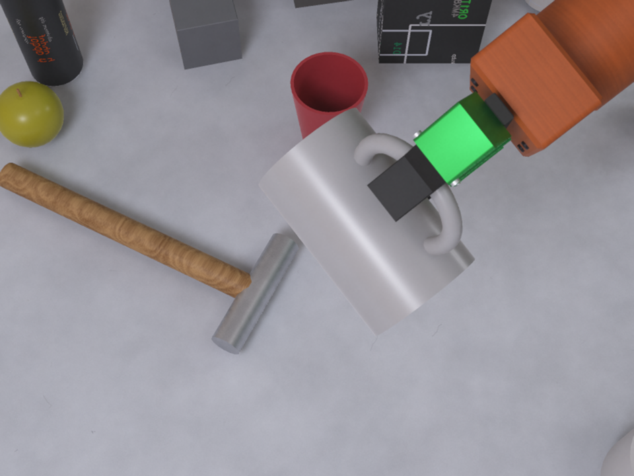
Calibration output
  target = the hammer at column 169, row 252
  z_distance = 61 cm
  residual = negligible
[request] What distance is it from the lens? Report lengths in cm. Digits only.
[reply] 61
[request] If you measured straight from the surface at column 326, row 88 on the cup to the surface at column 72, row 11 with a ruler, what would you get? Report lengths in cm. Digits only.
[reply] 23.2
